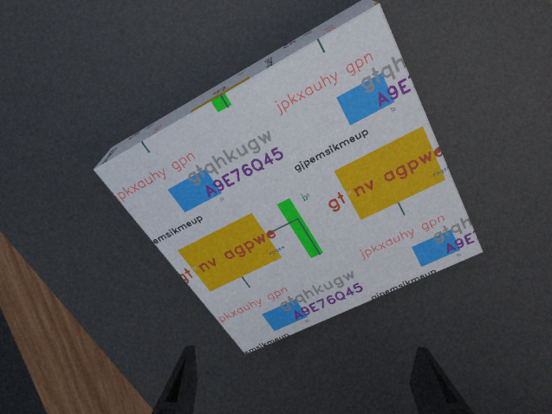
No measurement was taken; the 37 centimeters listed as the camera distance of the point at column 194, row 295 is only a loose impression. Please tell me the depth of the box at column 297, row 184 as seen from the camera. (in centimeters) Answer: 21.1 centimeters
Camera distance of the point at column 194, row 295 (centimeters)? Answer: 27.8 centimeters
